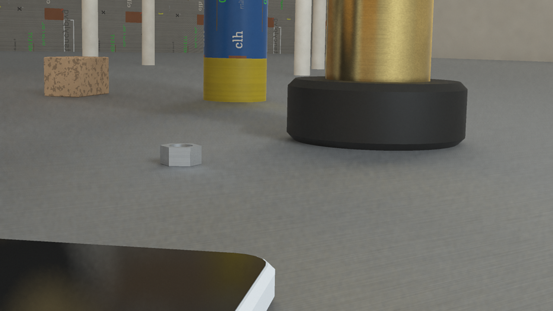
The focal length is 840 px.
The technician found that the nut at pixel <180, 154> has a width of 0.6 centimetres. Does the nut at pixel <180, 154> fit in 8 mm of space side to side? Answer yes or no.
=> Yes
